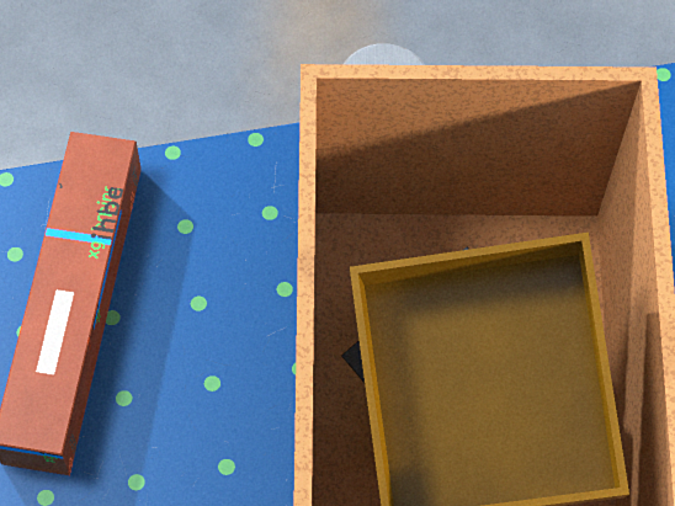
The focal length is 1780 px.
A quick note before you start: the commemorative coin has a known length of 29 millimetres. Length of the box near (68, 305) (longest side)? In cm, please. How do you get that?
Depth: about 110.6 cm
Edges: (28, 468), (105, 137)
Apparent size = sqrt((105 - 28)^2 + (468 - 137)^2) = 340 px
True size = depth * apparent size / focal length = 110.6 * 340 / 1780 = 21.1 cm
